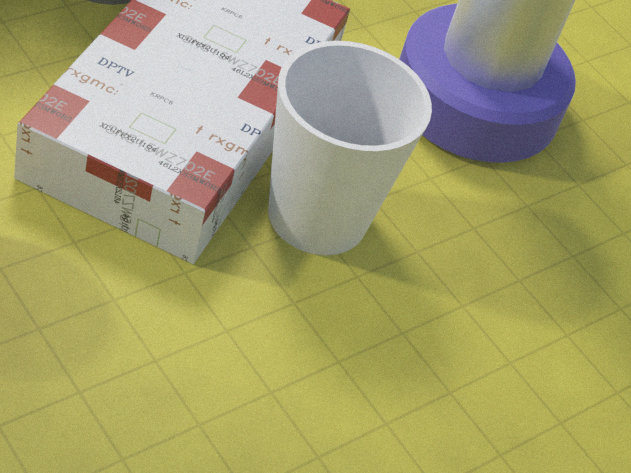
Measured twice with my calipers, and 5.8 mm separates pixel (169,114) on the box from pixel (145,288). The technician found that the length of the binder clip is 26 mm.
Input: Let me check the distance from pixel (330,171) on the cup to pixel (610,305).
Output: about 161 mm
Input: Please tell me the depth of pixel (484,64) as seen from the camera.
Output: about 677 mm
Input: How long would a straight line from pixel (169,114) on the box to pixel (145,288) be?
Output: That 5.8 mm doesn't fit this picture. I'd estimate 80 mm.
